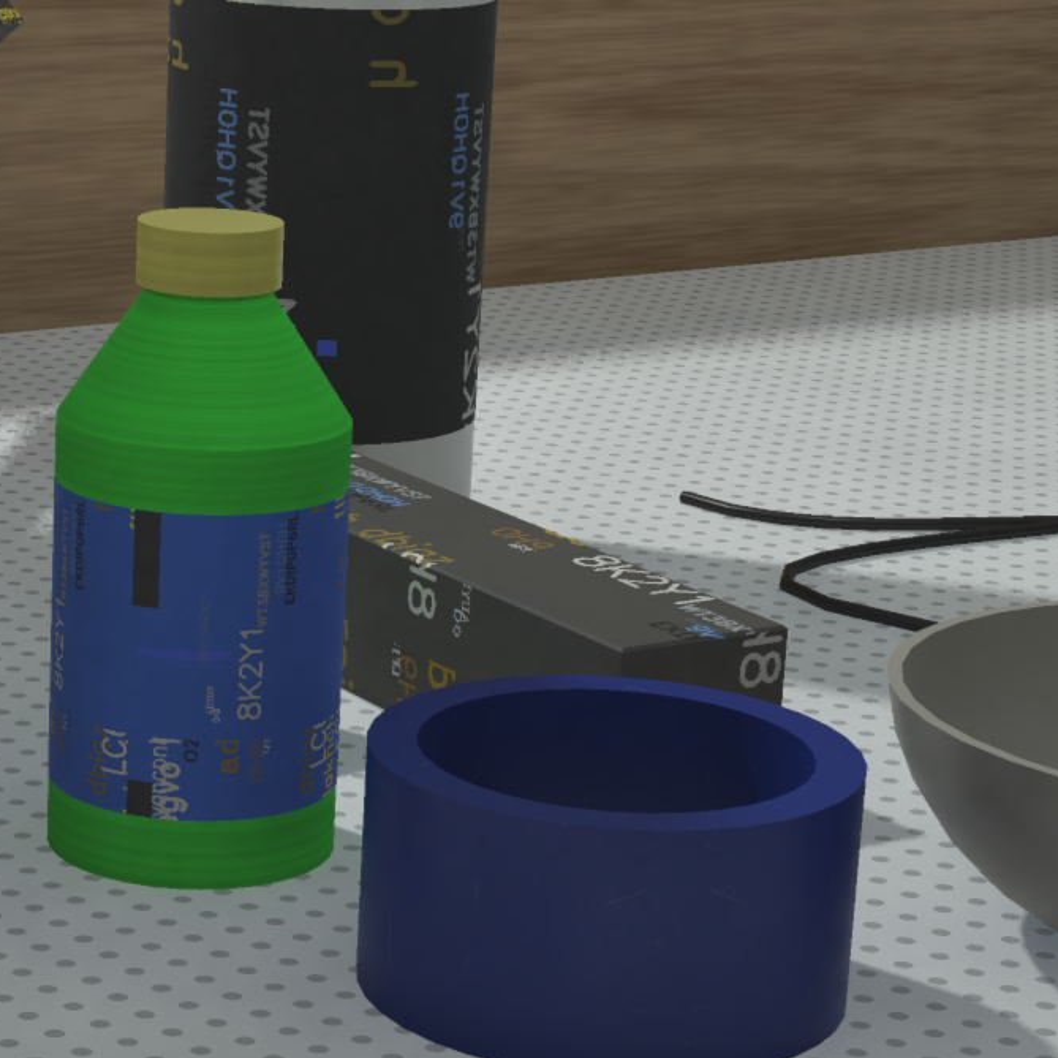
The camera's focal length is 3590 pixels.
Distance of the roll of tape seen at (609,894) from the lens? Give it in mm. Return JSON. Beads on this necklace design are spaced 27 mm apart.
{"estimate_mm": 644}

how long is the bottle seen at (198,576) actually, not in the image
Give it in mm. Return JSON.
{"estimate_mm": 139}

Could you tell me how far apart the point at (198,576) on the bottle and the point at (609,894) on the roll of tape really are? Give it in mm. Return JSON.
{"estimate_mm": 123}

